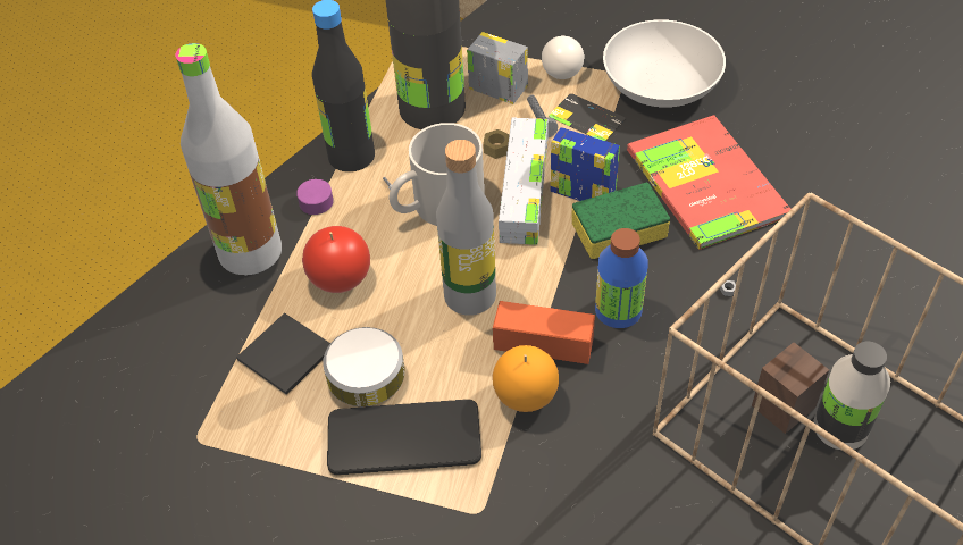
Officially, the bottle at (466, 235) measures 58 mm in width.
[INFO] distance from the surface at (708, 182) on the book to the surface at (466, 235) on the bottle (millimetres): 366
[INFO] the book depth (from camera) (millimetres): 1376
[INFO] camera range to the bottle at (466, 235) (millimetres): 1168
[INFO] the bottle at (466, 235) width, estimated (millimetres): 58
